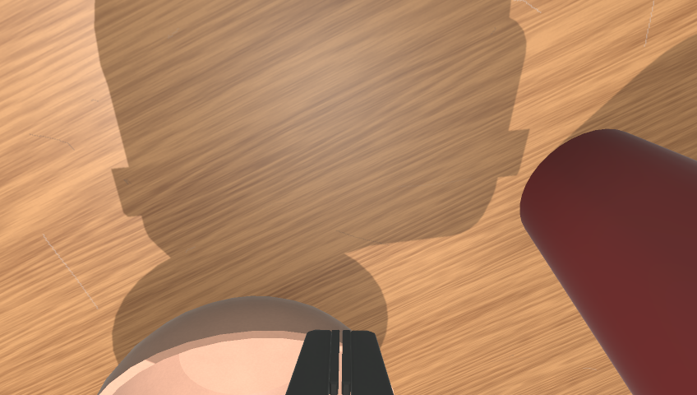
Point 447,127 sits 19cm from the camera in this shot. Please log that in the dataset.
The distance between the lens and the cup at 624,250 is 15cm.
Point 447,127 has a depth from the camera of 19cm.
